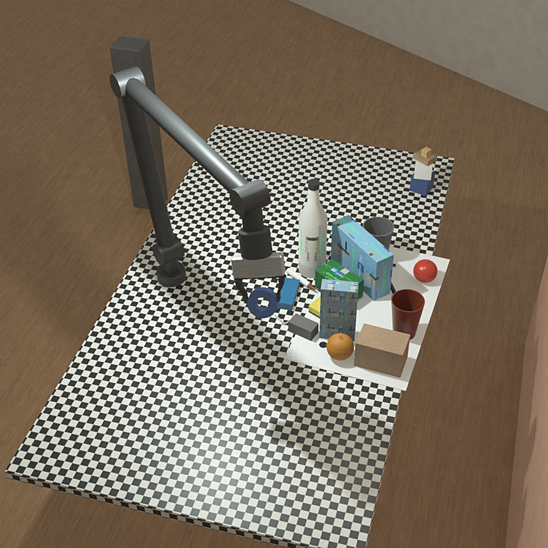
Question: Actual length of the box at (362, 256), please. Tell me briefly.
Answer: The span of the box at (362, 256) along its longest direction is 0.23 metres.

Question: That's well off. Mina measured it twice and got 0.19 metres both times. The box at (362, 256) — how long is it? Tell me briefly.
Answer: Along its longest axis, the box at (362, 256) measures 0.19 metres.

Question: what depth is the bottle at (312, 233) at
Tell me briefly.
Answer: The range from the camera to the bottle at (312, 233) is 1.95 metres.

